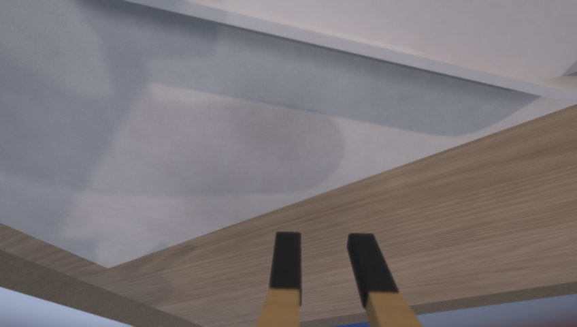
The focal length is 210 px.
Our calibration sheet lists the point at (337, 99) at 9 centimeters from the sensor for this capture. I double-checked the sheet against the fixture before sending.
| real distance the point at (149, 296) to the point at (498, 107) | 32.4 centimeters |
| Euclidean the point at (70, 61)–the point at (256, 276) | 19.5 centimeters |
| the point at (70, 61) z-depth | 8 centimeters |
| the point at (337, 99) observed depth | 9 centimeters |
